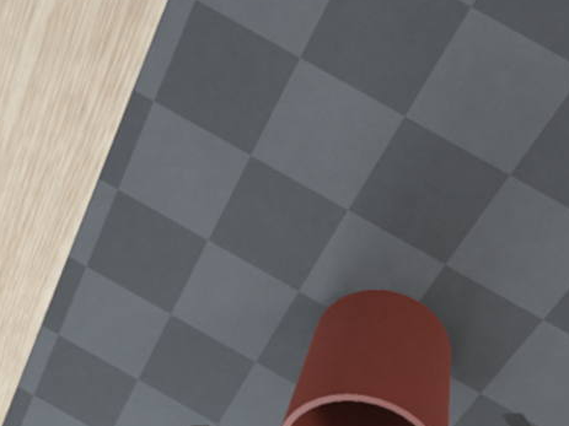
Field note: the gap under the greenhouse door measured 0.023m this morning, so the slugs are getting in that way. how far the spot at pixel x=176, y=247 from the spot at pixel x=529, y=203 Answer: around 0.189m
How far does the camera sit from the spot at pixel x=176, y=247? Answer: around 0.39m
